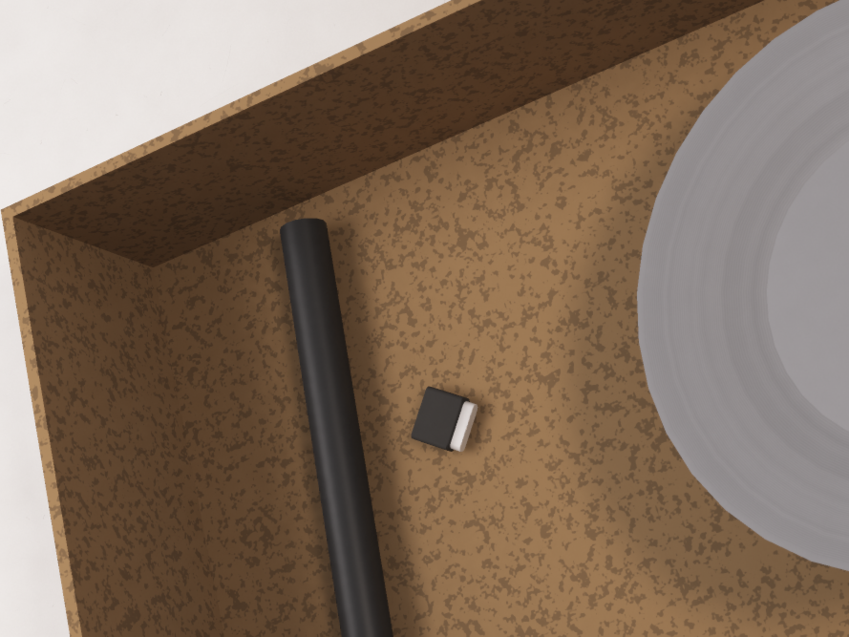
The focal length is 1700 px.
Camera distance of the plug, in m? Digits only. 0.85
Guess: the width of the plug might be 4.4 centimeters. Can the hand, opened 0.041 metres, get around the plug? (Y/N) Y
